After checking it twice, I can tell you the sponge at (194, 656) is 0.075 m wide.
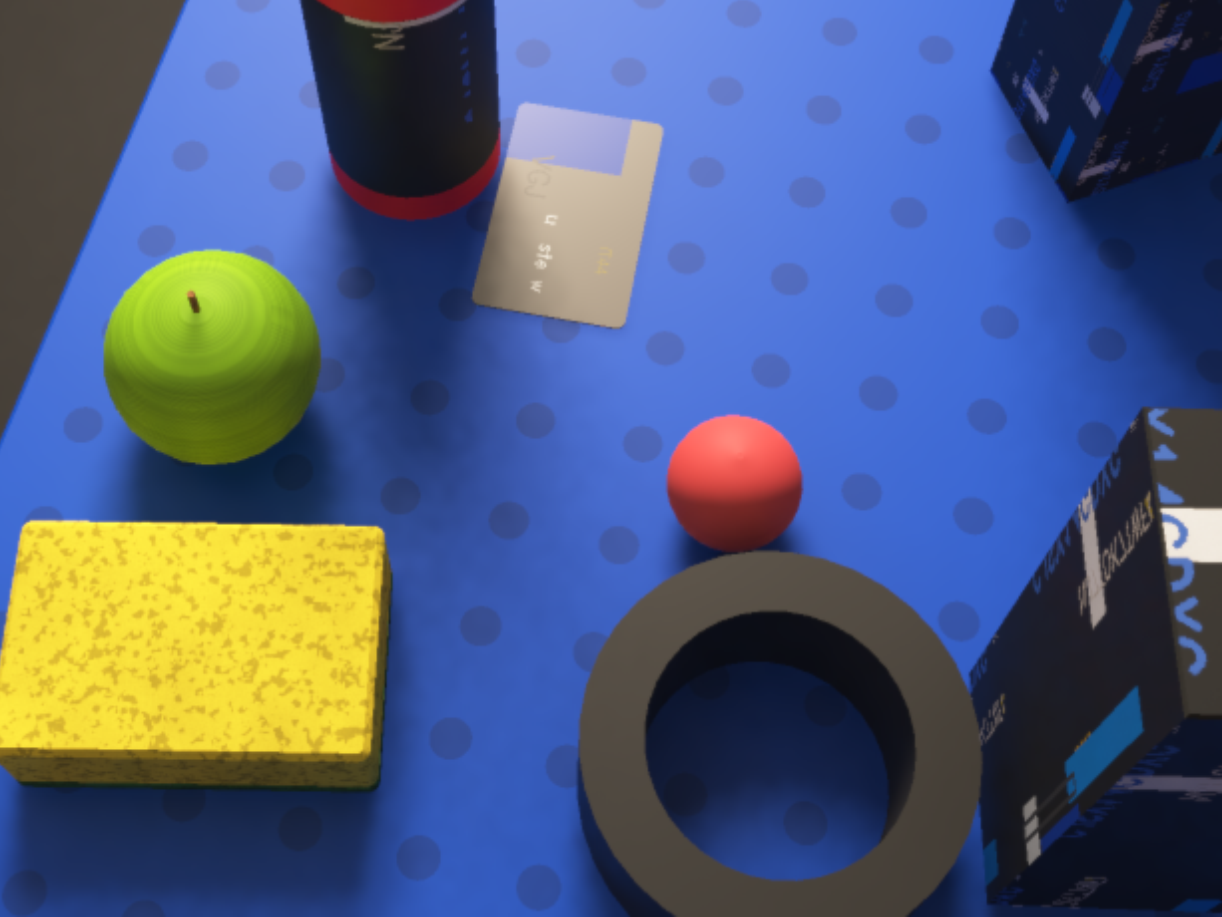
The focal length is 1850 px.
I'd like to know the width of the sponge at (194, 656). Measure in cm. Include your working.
Actual size ≈ 7.5 cm (as stated)
Answer: 7.5 cm
